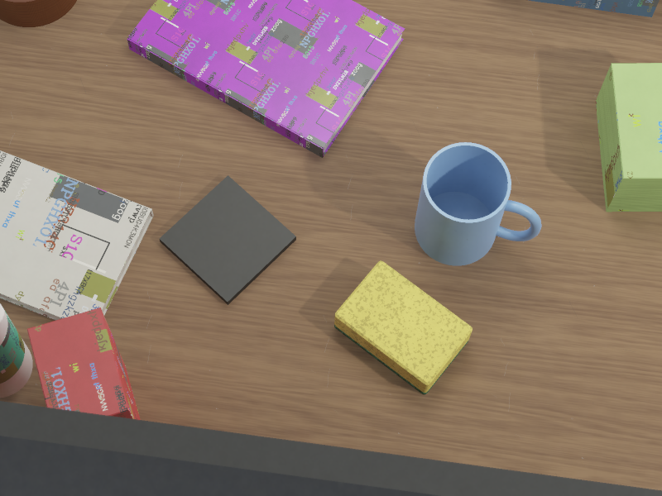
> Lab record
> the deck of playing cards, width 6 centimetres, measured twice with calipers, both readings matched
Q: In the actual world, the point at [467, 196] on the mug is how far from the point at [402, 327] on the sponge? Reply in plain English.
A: 16.2 centimetres or so.
